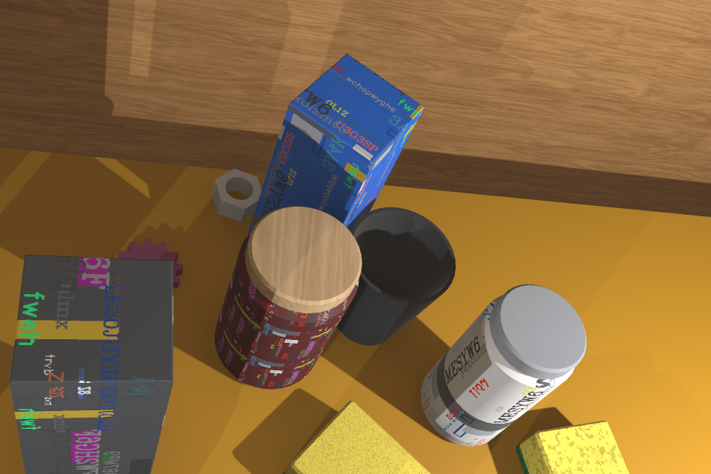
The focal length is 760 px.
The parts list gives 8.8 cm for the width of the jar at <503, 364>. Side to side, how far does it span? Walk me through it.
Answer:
Actual size = 8.8 cm (as stated)
No estimate is needed, so the answer is 8.8 cm.
